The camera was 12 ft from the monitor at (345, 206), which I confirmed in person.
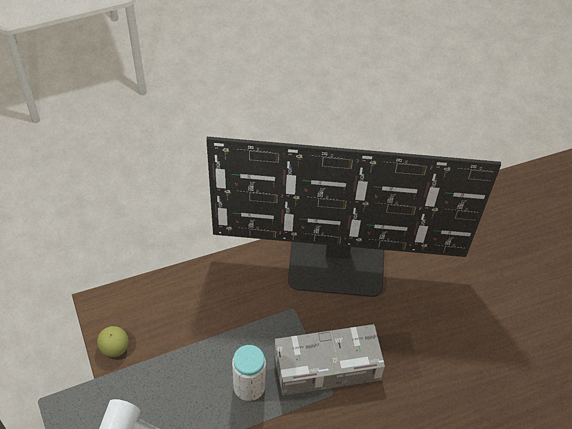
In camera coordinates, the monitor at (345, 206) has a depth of 12 ft.
